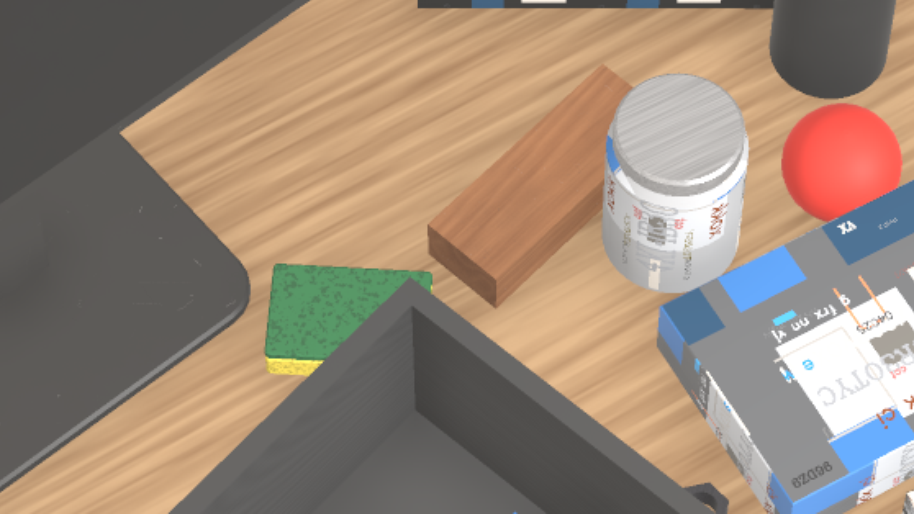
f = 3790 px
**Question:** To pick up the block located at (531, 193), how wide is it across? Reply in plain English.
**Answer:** Just about 0.06 meters.

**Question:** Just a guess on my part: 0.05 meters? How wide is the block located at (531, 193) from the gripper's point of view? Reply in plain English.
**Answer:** Looks like 0.06 meters.

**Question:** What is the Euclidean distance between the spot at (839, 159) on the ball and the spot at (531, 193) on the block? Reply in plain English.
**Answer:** About 0.17 meters, straight-line.

